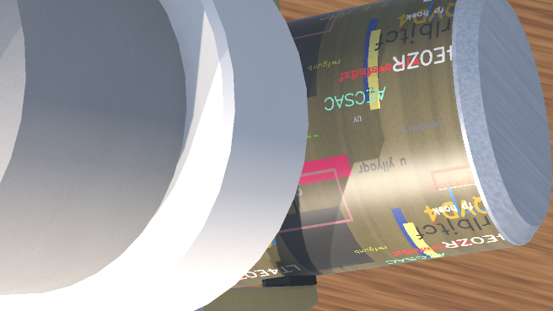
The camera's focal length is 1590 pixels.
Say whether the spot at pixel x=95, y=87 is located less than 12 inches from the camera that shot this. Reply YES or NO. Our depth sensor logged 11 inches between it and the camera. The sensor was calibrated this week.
YES.
